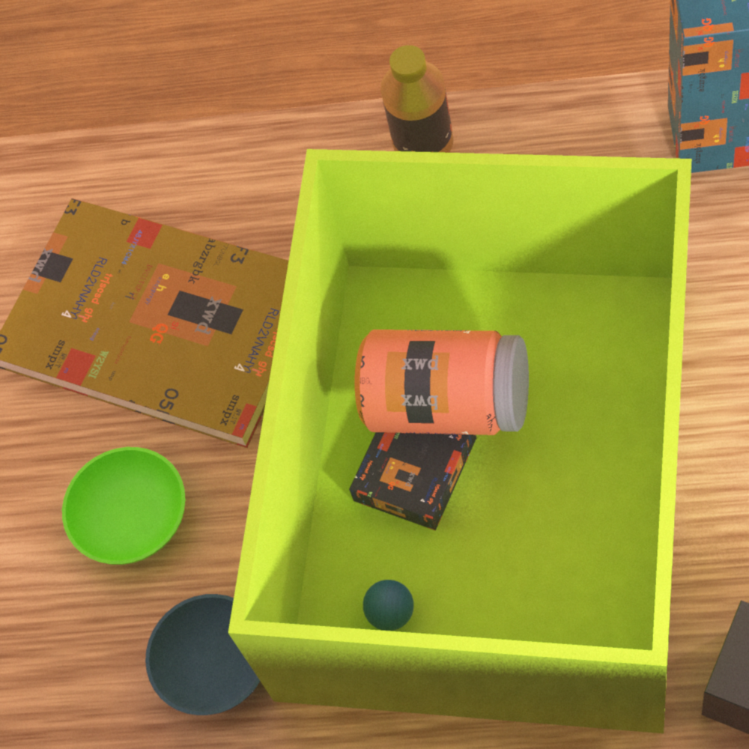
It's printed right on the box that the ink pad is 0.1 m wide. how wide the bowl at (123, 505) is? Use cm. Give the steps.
Depth ≈ 142.7 cm
Edges: (62, 505), (184, 505)
Apparent size = 184 - 62 = 122 px
Focal length ≈ 1740 px
Actual size = depth × apparent size / focal length = 142.7 × 122 / 1740 = 10.0 cm
